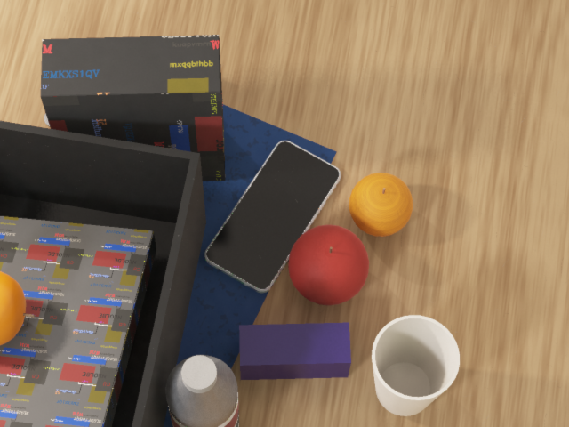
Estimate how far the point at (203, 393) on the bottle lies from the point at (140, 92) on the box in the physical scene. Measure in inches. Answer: 11.1 inches.
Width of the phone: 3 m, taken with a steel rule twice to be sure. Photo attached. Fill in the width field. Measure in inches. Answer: I think there's been a mix-up: it looks like 3 inches, not 3 m.
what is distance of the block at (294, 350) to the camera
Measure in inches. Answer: 51.7 inches.
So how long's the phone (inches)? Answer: 6.3 inches.
